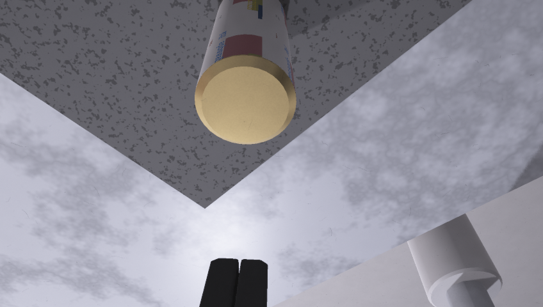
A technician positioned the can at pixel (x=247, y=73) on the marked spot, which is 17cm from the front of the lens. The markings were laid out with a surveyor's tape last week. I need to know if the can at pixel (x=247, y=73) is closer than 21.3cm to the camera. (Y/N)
Y

